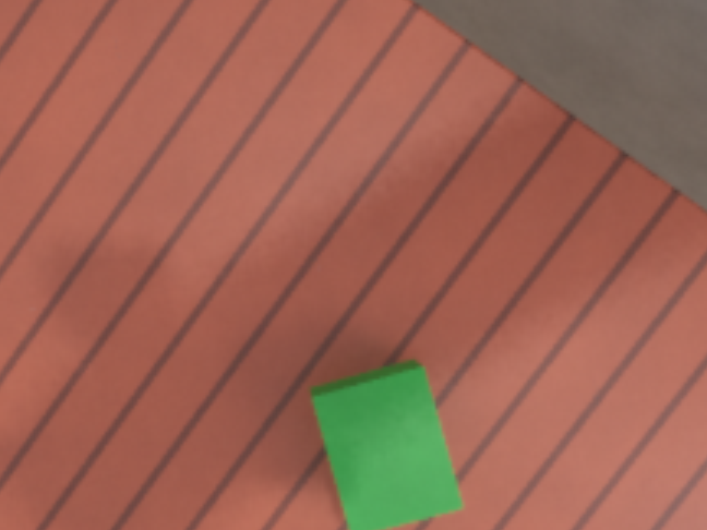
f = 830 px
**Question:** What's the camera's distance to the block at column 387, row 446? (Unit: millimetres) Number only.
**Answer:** 315

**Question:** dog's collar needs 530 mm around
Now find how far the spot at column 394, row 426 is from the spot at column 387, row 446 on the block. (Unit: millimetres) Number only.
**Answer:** 8

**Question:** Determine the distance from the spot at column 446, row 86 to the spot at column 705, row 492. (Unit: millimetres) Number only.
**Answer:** 191

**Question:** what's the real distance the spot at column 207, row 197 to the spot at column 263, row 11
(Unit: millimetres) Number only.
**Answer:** 77

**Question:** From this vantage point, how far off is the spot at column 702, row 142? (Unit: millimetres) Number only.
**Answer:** 548

